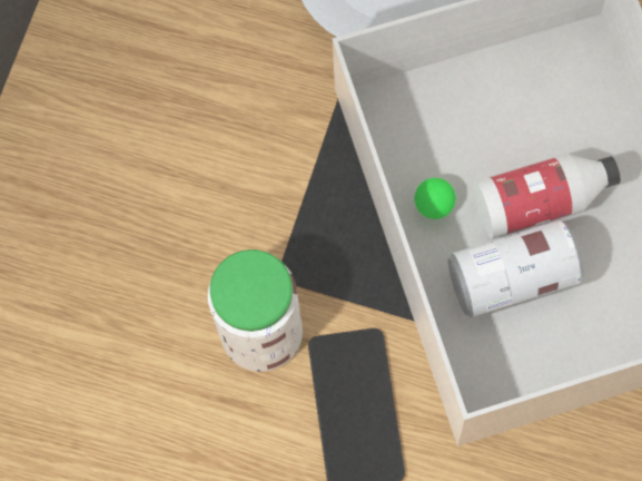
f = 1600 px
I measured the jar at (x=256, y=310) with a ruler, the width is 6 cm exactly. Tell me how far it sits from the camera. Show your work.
Actual span = 6.0 cm (given)
Edges: (215, 323), (297, 296)
Span in the image = sqrt((297 - 215)^2 + (323 - 296)^2) = 86 px
Distance = focal length * actual span / span in the image = 1600 * 6.0 / 86 = 111.6 cm
